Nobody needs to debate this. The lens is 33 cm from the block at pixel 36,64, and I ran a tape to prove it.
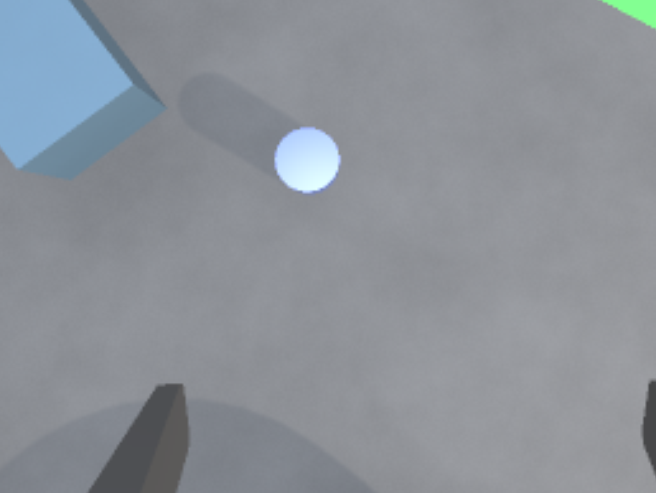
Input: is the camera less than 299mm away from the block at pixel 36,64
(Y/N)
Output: N
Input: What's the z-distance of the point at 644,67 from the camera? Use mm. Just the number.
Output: 391
